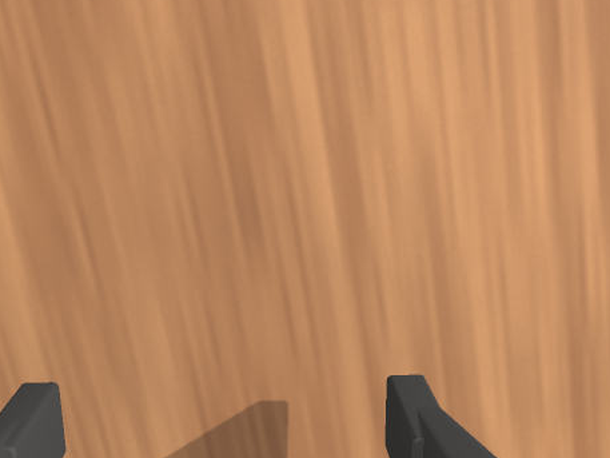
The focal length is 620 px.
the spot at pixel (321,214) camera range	13.9 centimetres
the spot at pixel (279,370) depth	14.8 centimetres
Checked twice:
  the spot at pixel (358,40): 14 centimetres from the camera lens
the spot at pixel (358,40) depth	14 centimetres
